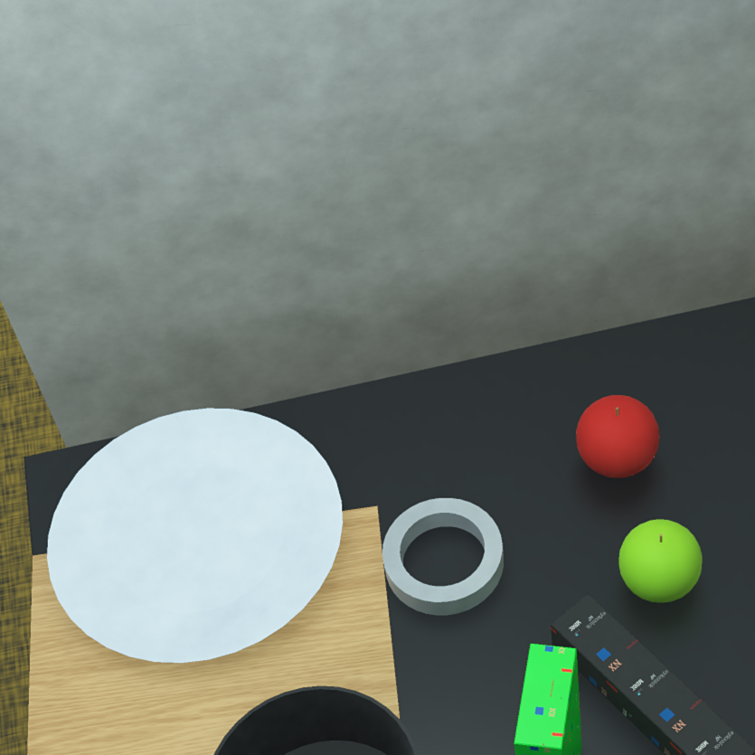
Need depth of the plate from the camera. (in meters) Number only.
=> 1.67
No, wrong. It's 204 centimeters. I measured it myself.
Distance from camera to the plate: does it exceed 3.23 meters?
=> no
